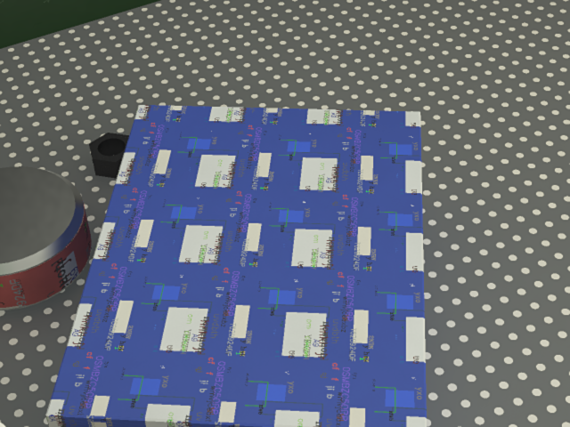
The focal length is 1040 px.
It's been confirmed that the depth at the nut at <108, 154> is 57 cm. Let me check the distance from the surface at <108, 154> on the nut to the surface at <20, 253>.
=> 11 cm
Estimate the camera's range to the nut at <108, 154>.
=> 57 cm
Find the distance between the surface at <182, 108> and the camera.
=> 50.9 cm
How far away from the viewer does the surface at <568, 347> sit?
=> 46.5 cm
